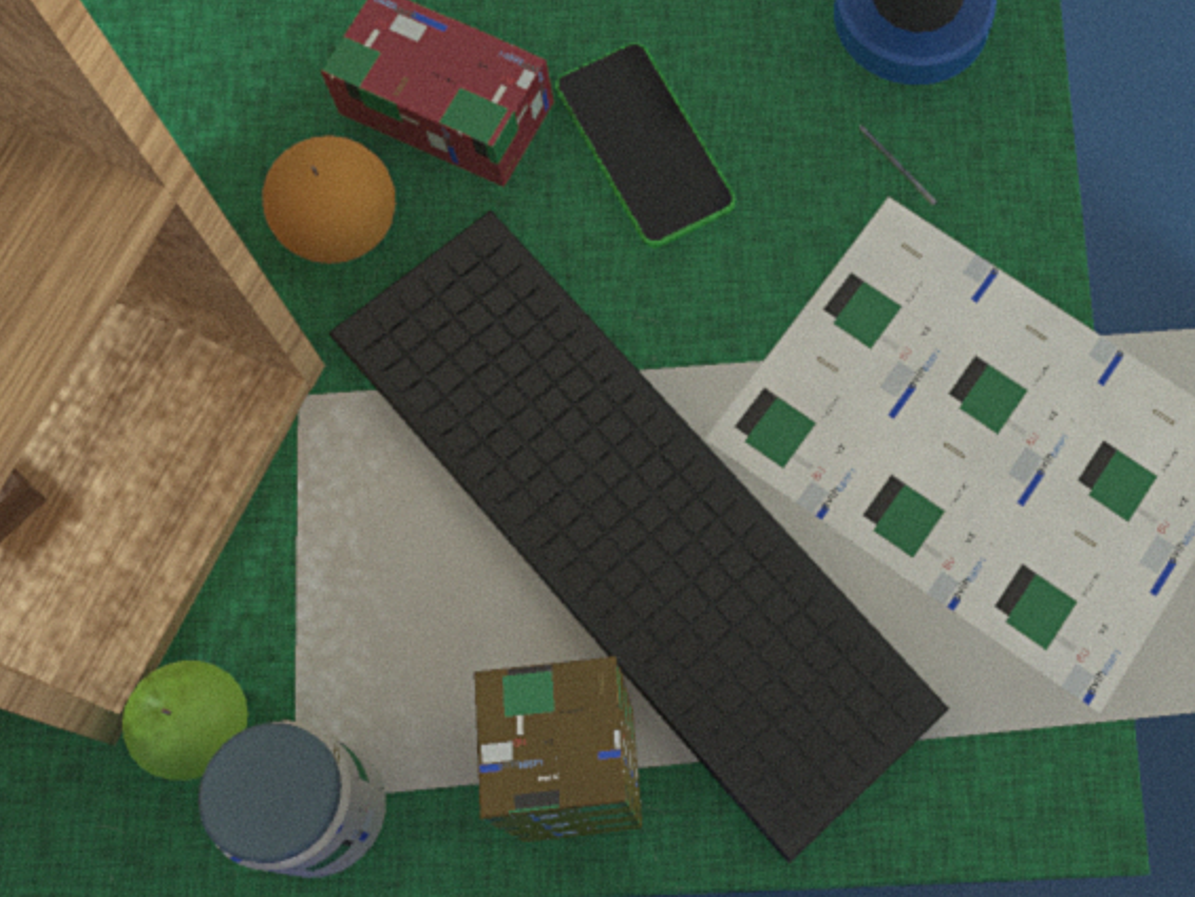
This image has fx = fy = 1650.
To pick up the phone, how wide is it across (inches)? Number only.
2.6
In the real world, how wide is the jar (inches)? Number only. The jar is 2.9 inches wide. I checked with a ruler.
2.9
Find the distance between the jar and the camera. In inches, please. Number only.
33.3
